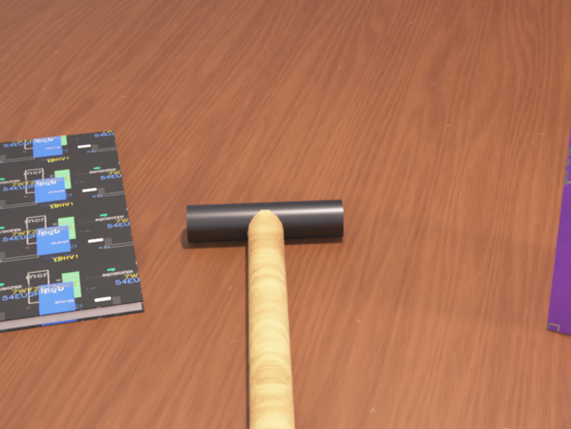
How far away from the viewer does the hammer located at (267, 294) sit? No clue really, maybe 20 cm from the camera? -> 70.2 cm
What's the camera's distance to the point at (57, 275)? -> 75.5 cm
